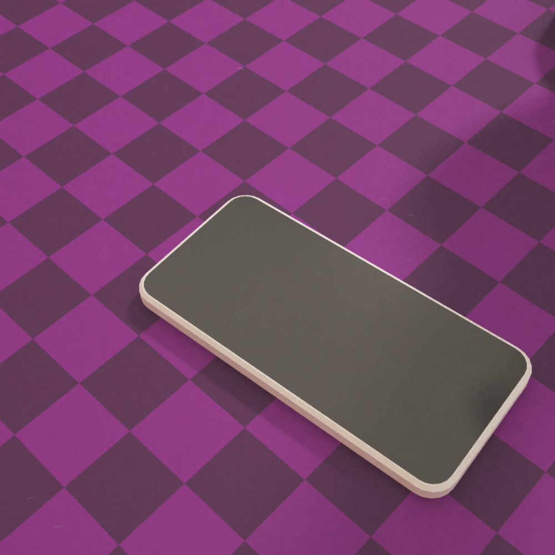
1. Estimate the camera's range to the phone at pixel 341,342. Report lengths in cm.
30.4 centimeters
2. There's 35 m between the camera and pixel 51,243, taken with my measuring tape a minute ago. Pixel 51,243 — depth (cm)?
It looks closer to 34.7 centimeters, so I'd double-check that 35 m.
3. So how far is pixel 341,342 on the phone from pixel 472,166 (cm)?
11.8 centimeters
